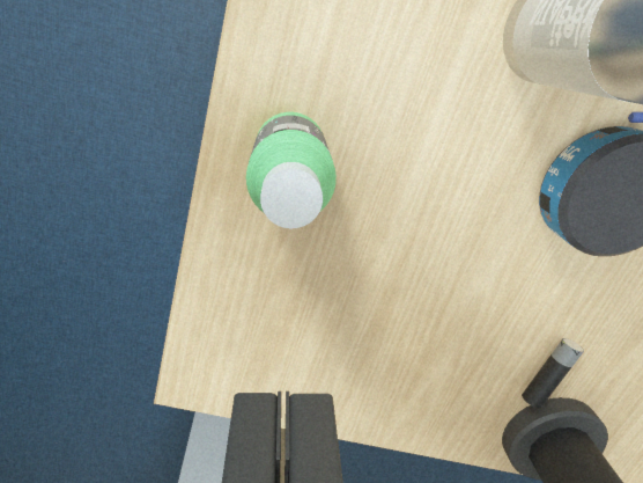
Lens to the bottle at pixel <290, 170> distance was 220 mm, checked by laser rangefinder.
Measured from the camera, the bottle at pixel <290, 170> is 220 mm away.
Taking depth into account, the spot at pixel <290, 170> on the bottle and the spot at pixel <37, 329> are 1304 mm apart.
